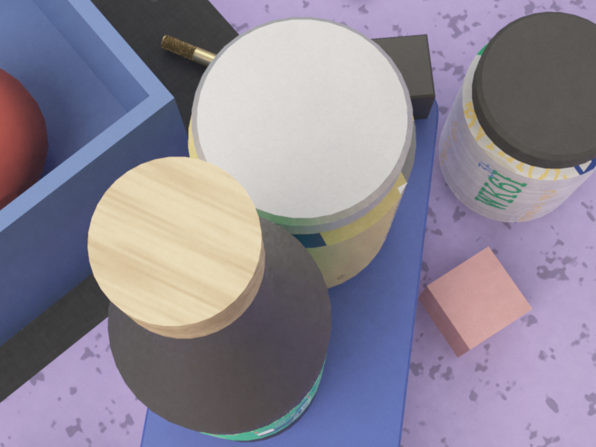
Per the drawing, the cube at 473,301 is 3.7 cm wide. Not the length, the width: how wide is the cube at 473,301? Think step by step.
Real size = 3.7 cm (given)
No estimate is needed, so the answer is 3.7 cm.
